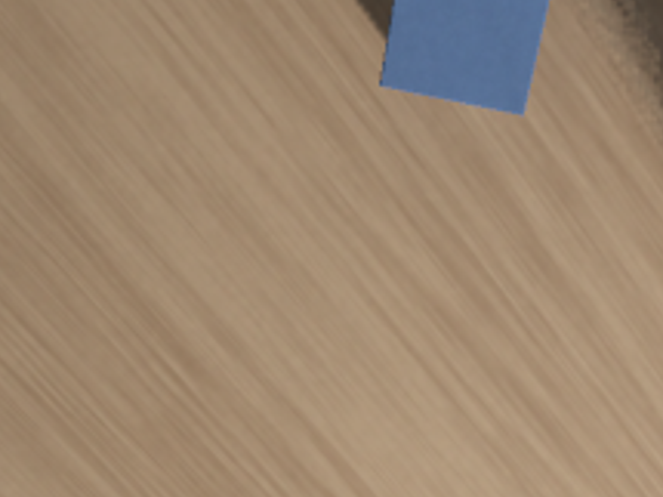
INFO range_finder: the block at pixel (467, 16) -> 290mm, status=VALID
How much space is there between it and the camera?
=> 290mm.
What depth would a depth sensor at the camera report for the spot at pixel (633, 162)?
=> 343mm.
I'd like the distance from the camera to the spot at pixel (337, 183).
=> 371mm.
